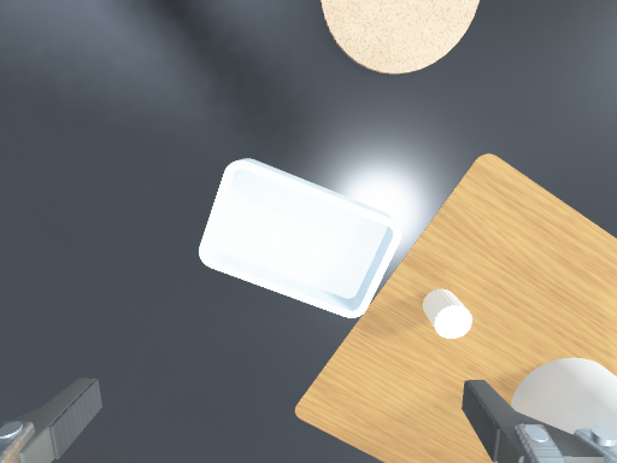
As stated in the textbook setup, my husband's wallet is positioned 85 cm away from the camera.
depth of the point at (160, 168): 25.7 cm
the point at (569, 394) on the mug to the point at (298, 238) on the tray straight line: 23.6 cm
